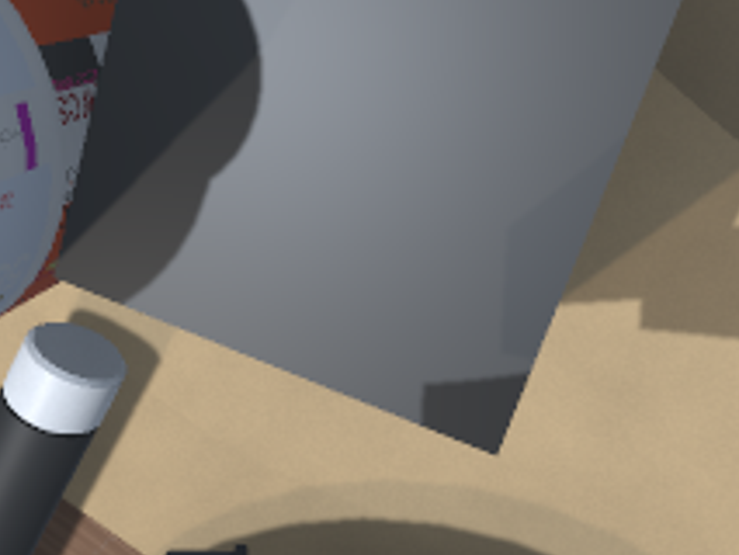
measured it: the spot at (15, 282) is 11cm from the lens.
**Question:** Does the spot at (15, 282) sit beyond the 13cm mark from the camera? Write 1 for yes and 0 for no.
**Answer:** 0

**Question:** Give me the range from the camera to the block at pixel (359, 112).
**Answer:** 10.1cm

